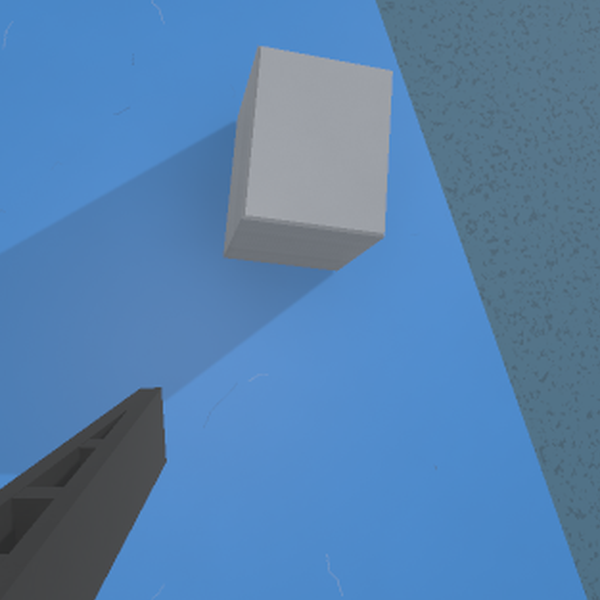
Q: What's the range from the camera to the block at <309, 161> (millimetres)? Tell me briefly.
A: It's 208 mm away.
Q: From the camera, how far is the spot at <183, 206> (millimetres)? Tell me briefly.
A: It's roughly 259 mm from the lens.
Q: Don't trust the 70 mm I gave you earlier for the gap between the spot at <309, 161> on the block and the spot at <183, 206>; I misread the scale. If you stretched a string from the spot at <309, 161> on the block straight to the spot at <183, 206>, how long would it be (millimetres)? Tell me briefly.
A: About 71 mm, straight-line.
